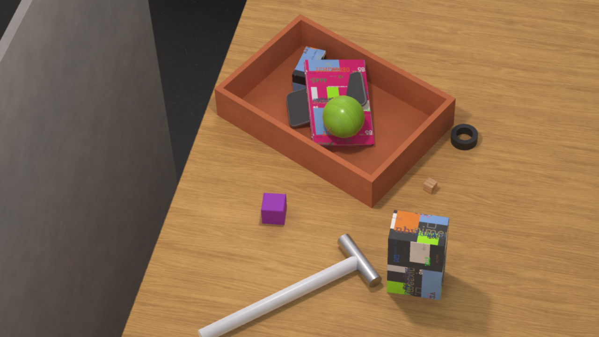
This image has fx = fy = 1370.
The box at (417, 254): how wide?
0.1 m
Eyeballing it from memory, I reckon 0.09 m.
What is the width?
0.1 m
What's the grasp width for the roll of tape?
0.05 m
